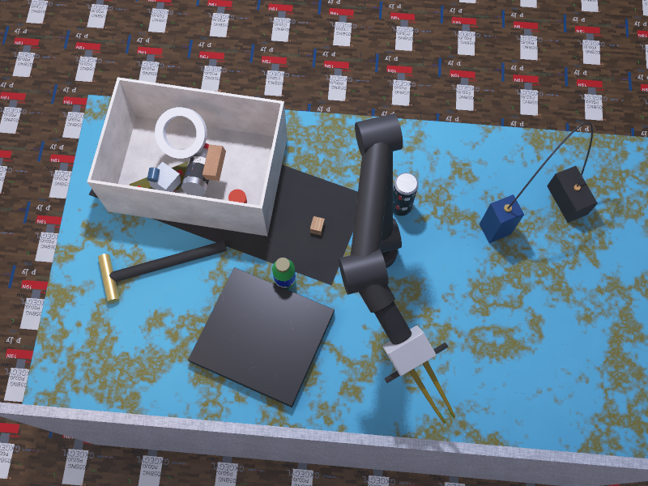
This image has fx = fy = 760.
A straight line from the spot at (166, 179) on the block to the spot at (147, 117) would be 24 centimetres long.
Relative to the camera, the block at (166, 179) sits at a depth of 170 centimetres.
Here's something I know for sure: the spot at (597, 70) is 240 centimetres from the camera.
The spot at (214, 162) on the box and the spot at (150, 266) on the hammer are 25 centimetres apart.
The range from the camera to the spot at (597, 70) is 240 centimetres.
